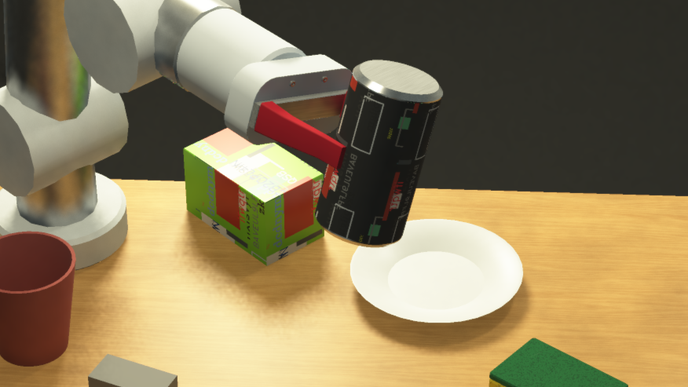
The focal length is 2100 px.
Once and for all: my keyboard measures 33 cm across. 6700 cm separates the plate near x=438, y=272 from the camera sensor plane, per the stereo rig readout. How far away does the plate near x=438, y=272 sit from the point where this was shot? I think there's been a mix-up: it looks like 188 cm, not 6700 cm.
